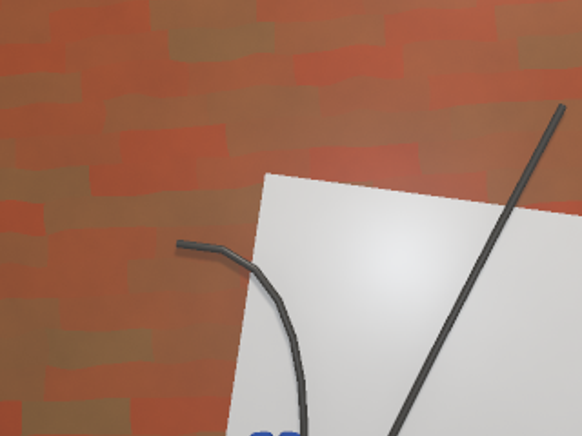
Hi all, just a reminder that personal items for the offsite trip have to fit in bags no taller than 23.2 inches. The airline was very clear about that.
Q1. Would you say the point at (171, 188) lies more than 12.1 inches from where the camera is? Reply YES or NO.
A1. YES

